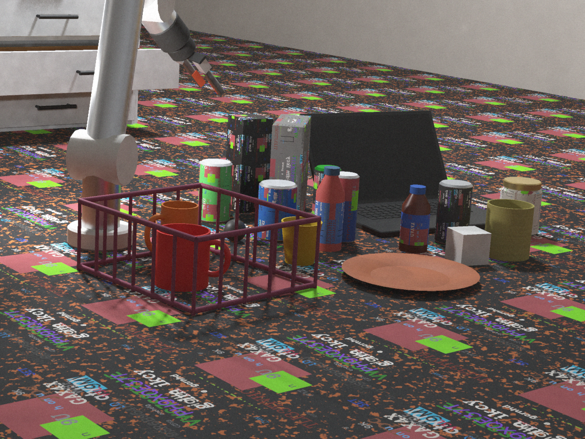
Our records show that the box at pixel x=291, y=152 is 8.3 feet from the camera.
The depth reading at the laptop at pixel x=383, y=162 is 9.2 feet.
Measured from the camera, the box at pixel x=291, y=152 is 8.3 feet away.
